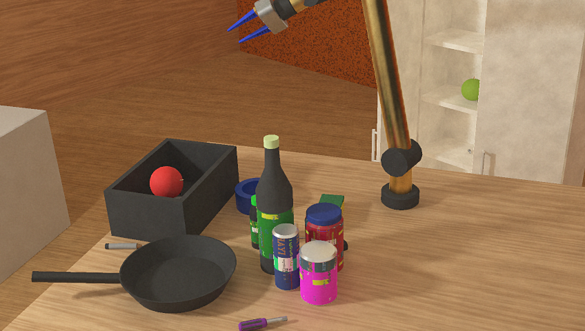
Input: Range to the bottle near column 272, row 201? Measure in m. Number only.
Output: 1.35
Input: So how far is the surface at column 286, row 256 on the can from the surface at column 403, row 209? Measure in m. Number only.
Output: 0.43
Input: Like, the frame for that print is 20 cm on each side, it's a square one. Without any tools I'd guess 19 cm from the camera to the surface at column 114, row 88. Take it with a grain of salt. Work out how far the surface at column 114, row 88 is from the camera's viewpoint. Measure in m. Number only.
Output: 4.7
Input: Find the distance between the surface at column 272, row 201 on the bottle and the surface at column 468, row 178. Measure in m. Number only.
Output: 0.66
